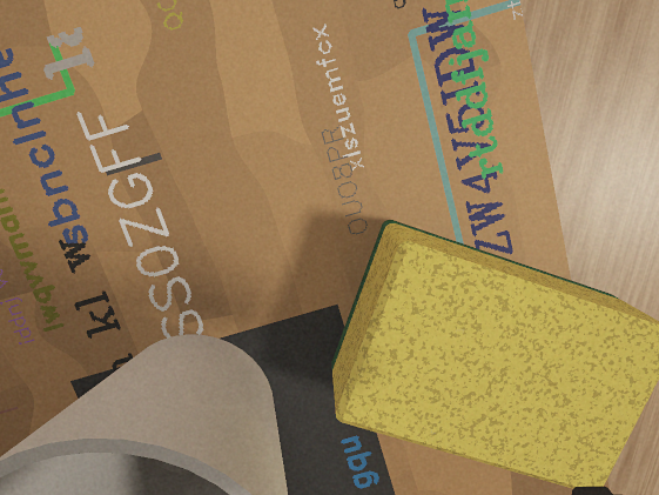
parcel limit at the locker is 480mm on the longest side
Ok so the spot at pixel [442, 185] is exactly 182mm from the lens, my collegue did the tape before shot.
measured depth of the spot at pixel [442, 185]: 182mm
